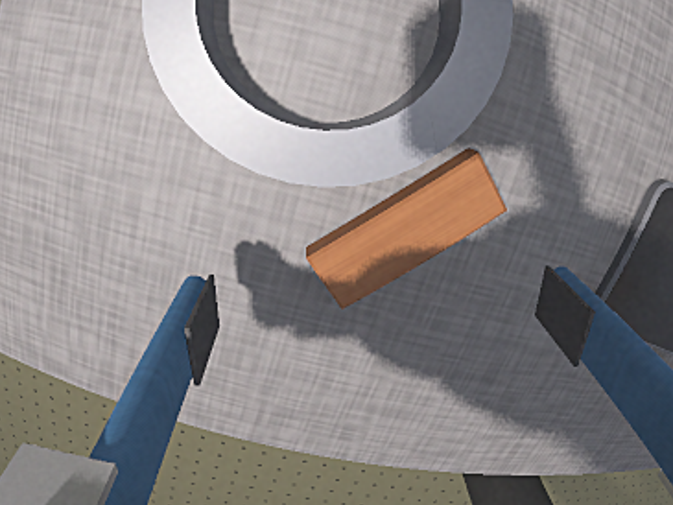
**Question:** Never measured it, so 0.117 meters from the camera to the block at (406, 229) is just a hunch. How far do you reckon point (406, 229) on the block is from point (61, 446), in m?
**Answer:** 1.432 meters

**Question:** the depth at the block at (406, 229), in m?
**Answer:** 0.145 meters

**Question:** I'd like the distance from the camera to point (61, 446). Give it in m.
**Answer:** 1.105 meters

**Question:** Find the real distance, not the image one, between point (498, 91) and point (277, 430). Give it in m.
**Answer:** 0.168 meters

